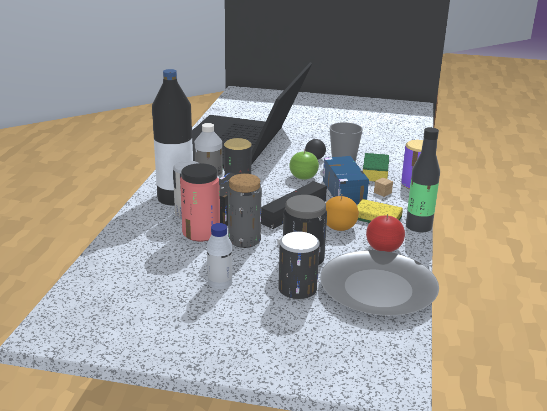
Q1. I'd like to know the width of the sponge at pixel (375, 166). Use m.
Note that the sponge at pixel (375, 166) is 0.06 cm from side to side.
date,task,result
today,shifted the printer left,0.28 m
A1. It looks closer to 0.06 m, so I'd double-check that 0.06 cm.

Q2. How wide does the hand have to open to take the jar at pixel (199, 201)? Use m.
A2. about 0.08 m

